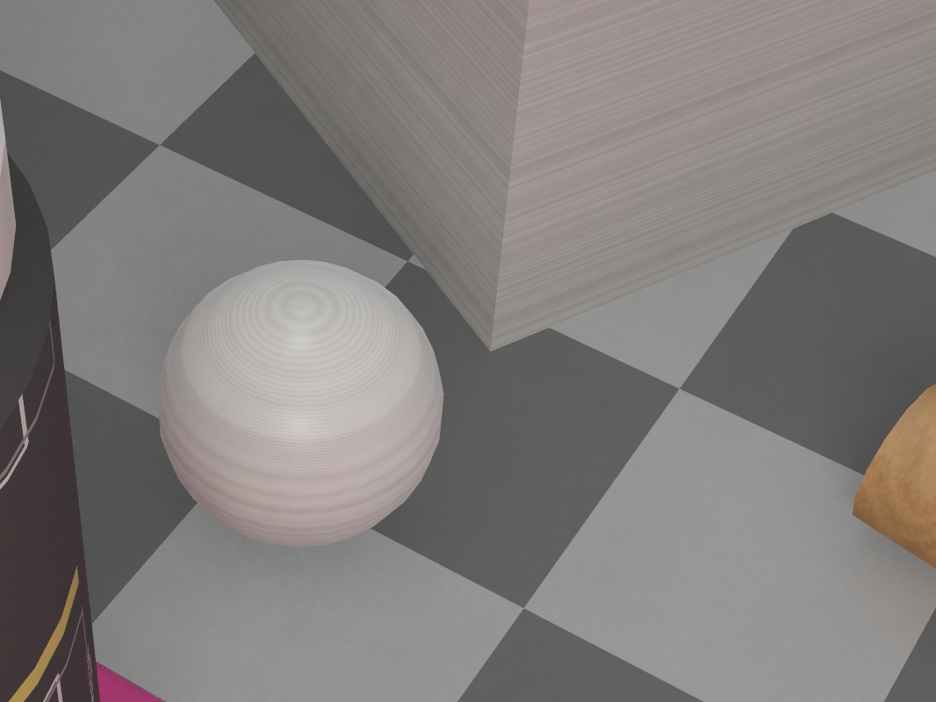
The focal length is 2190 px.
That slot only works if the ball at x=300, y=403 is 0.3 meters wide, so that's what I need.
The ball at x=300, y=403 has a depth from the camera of 0.31 meters.
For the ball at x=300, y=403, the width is 0.04 meters.
